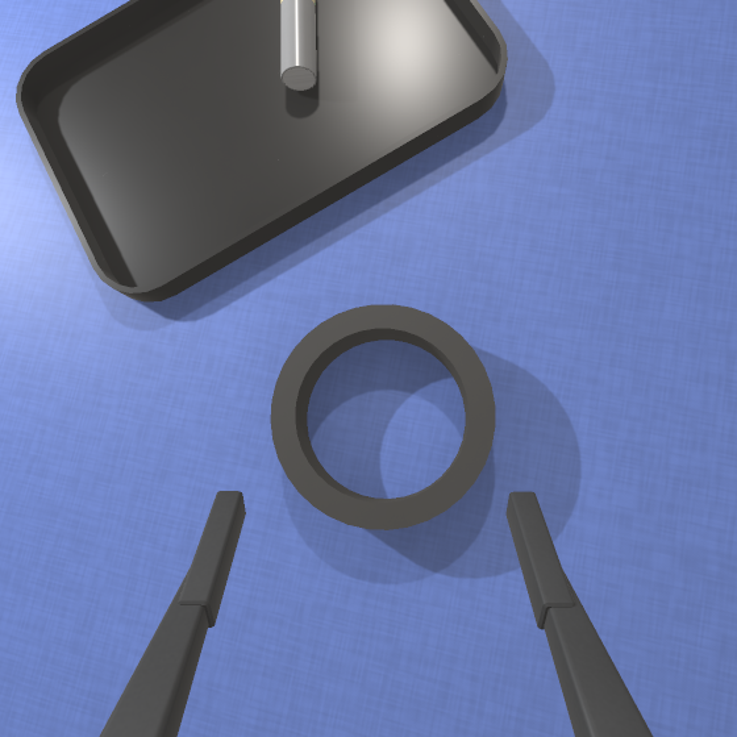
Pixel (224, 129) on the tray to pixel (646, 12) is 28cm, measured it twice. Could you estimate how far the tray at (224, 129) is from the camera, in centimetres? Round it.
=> Around 35cm
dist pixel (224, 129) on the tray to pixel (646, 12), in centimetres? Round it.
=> 28cm
